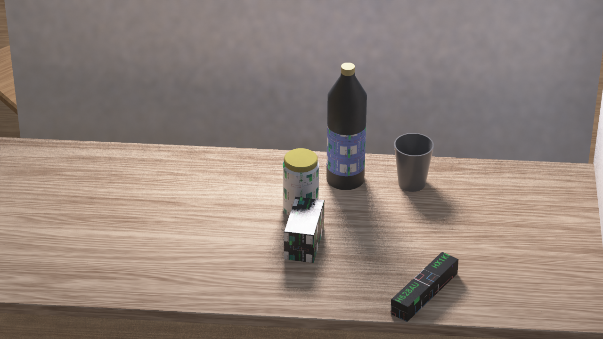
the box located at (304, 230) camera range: 3.7 m
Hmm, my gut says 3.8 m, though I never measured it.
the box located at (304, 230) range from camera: 3.7 m
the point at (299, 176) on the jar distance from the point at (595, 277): 0.7 m
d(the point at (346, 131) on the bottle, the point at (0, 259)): 0.8 m
